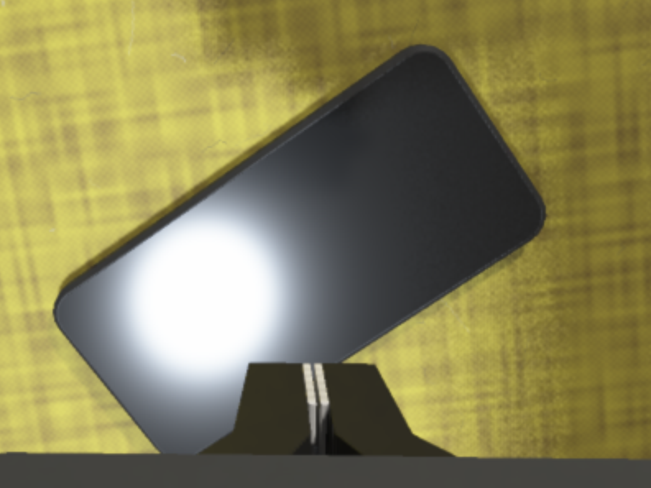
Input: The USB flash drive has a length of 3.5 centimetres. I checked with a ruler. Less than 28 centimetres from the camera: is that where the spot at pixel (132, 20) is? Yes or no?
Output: yes
